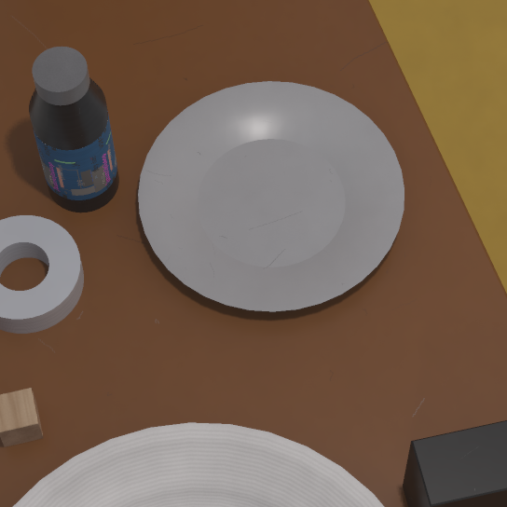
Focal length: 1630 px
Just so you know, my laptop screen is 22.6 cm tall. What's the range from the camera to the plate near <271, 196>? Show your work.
Real span ≈ 15.7 cm
Edge pixels: (138, 196), (404, 196)
Span in pixels = 404 - 138 = 266 px
Depth = focal length × real span / span in pixels = 1630 × 15.7 / 266 = 96.2 cm
